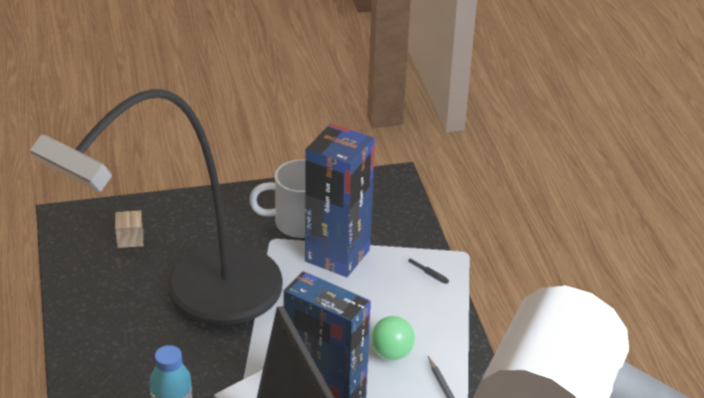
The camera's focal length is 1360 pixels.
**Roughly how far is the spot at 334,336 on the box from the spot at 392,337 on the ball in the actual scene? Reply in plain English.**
Roughly 0.16 meters.

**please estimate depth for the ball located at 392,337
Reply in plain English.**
Approximately 1.7 meters.

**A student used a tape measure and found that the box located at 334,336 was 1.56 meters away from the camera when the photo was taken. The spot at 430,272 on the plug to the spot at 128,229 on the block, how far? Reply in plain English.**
0.42 meters

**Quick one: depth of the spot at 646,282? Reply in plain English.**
That's 3.14 meters.

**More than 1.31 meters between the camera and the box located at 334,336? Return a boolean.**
True

